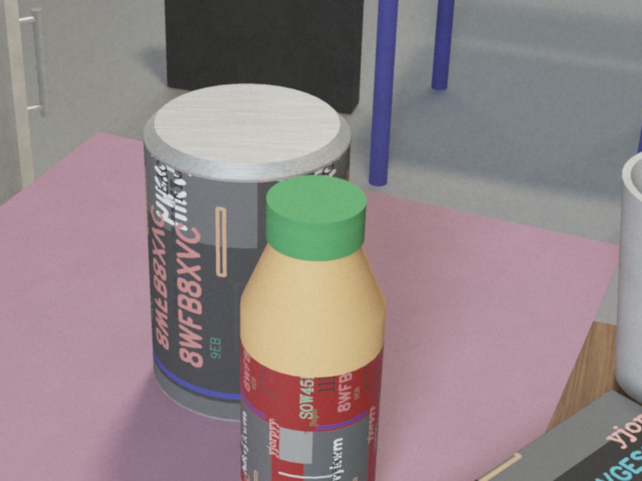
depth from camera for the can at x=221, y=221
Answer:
Roughly 17.3 inches from the viewpoint.
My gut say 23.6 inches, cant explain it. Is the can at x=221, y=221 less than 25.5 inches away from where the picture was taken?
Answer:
yes
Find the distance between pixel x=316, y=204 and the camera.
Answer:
Around 15.2 inches.
